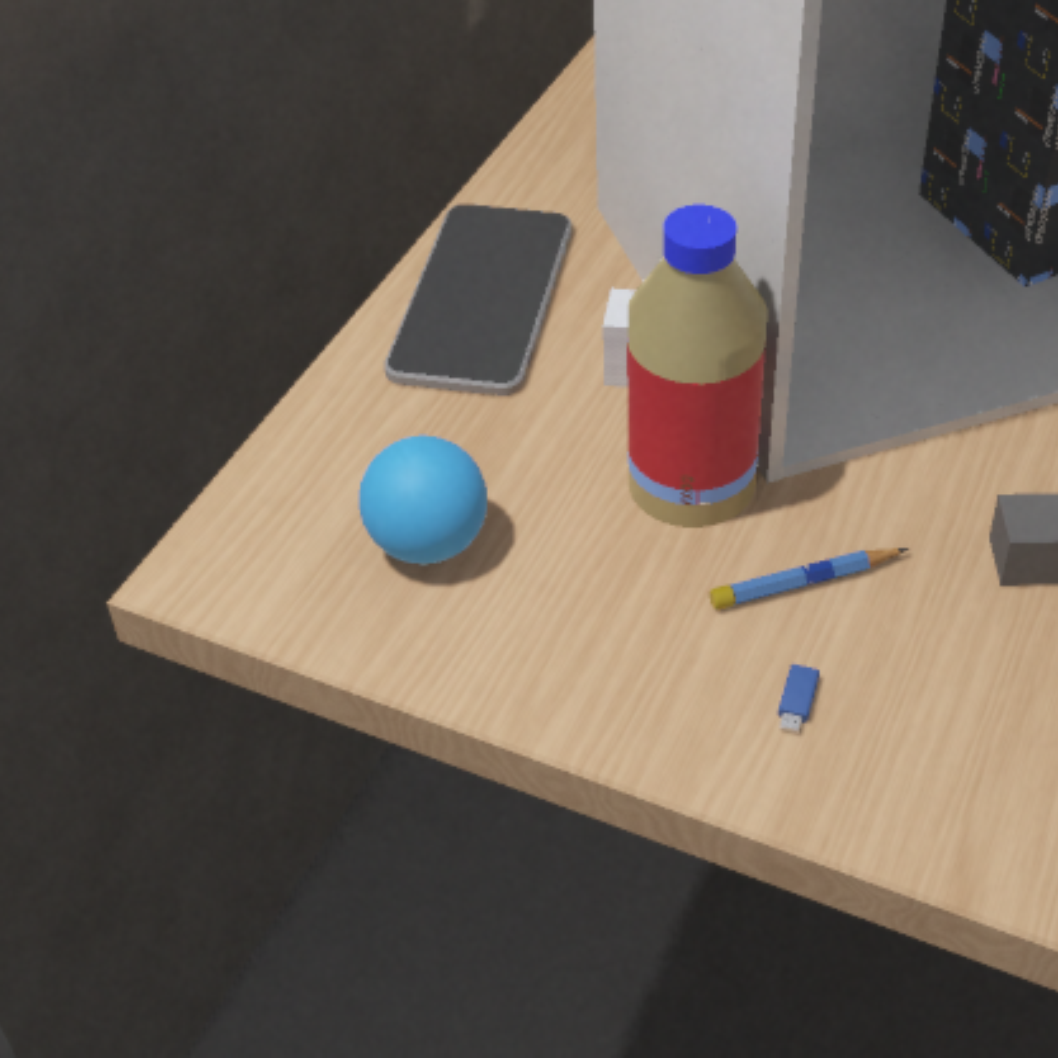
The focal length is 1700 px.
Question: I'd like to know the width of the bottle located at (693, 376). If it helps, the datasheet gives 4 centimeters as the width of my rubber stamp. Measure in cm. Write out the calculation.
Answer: Distance ≈ 72.8 cm
Edges: (627, 366), (762, 366)
Apparent size = 762 - 627 = 135 px
Real size = distance · apparent size / focal length = 72.8 · 135 / 1700 = 5.8 cm
